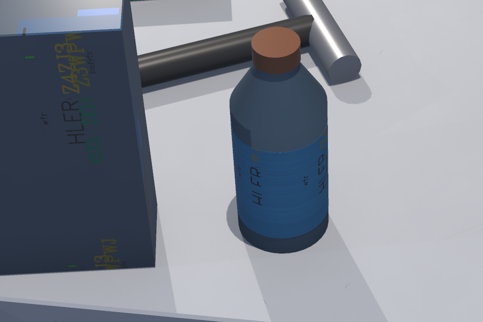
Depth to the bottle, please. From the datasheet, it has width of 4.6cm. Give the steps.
True span: about 4.6 cm (as stated)
Opposite edges: (231, 141), (327, 139)
Span in pixels = sqrt((327 - 231)^2 + (141 - 139)^2) = 96 px
Focal length: about 1340 px
Distance from the camera = focal length * true span / span in pixels = 1340 * 4.6 / 96 = 64.2 cm
